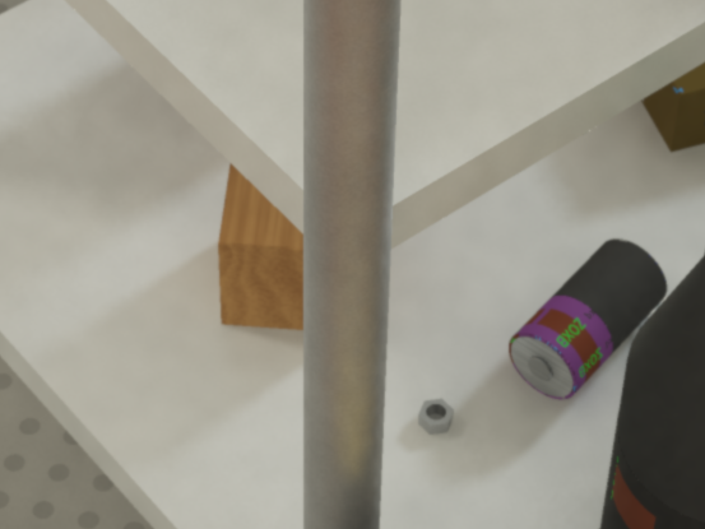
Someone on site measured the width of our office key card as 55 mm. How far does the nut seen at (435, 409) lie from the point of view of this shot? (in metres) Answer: The camera depth at the nut seen at (435, 409) is 0.783 m.
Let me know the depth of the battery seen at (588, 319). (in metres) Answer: Measured from the camera, the battery seen at (588, 319) is 0.778 m away.
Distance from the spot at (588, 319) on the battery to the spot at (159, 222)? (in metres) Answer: As the crow flies, the spot at (588, 319) on the battery to the spot at (159, 222) is 0.15 m.
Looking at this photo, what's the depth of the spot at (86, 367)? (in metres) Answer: The distance between the lens and the spot at (86, 367) is 0.795 m.
